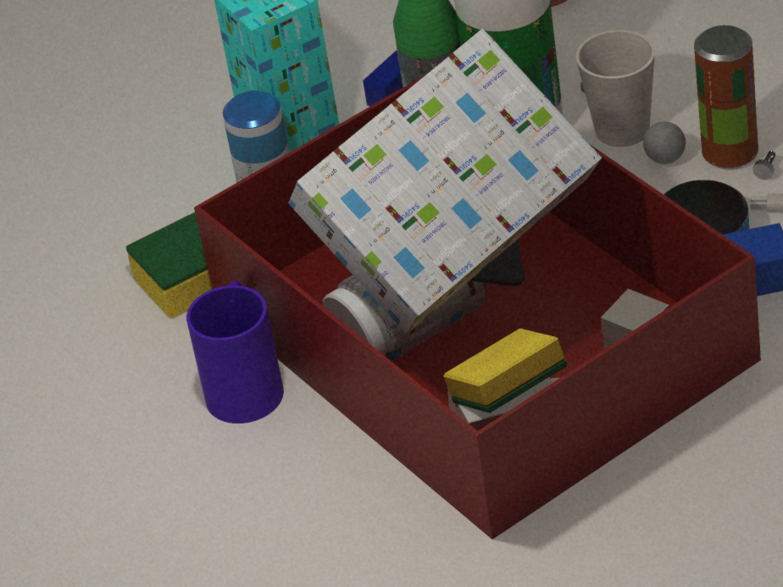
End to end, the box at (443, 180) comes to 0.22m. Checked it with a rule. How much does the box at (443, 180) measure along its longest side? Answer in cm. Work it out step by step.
True size = 22.0 cm, as given
No estimate is needed, so the answer is 22.0 cm.
